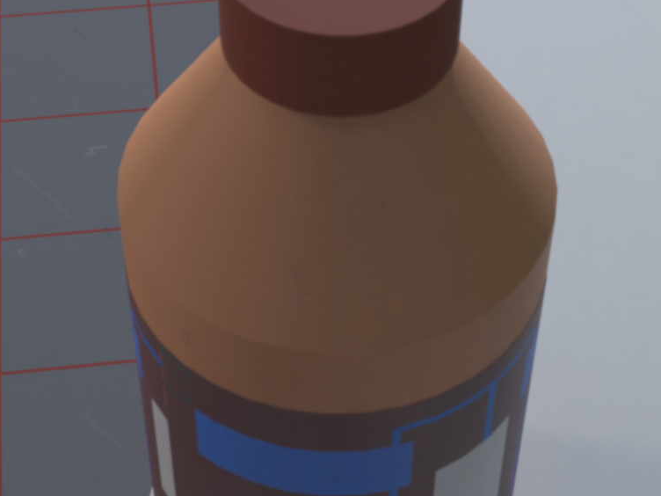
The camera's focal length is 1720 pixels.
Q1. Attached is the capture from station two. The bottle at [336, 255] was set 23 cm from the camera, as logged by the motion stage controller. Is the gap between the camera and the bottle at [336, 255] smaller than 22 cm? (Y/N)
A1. N

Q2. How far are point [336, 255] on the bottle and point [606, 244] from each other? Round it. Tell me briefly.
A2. It comes to 16 cm.

